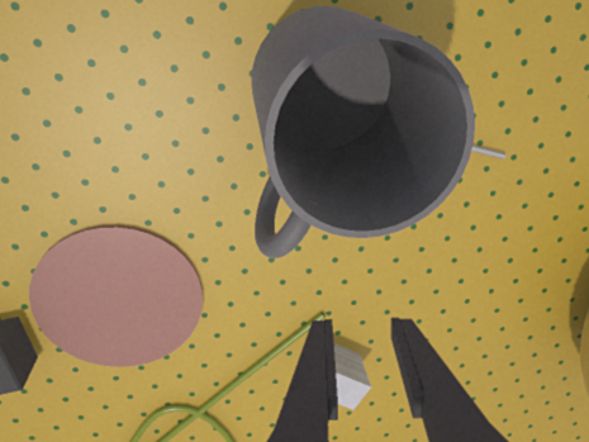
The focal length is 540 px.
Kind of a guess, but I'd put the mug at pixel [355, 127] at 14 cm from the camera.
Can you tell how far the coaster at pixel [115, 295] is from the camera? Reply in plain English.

The camera sees the coaster at pixel [115, 295] at a depth of 32.7 cm.

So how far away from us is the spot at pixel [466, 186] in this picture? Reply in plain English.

The depth at the spot at pixel [466, 186] is 32.7 cm.

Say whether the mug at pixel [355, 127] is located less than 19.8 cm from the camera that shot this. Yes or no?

No

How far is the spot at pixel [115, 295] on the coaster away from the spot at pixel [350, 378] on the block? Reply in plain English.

The straight-line distance between the spot at pixel [115, 295] on the coaster and the spot at pixel [350, 378] on the block is 15.1 cm.

